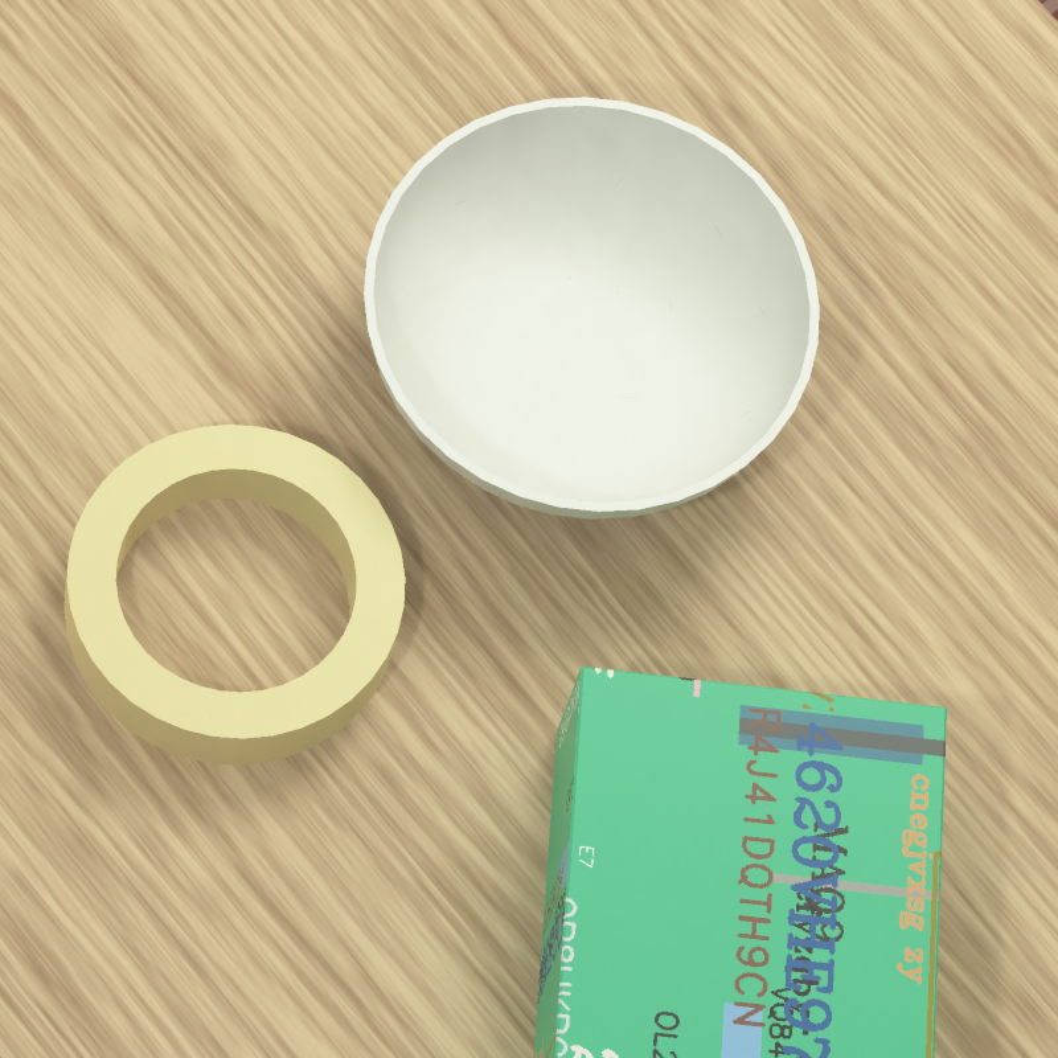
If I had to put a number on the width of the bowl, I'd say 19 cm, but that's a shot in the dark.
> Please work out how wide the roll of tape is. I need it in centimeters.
11 cm.
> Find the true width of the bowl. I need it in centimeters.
14 cm.
